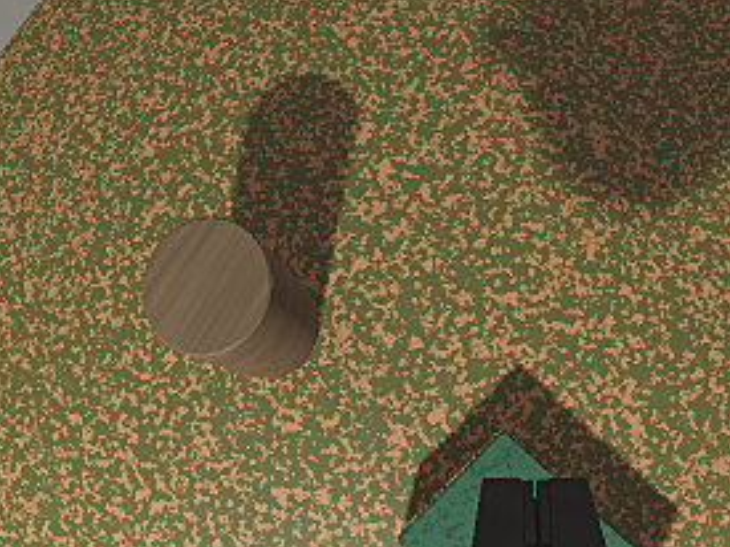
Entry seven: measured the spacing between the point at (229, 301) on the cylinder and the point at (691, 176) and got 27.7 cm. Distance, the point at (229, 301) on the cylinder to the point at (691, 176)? 27.7 cm
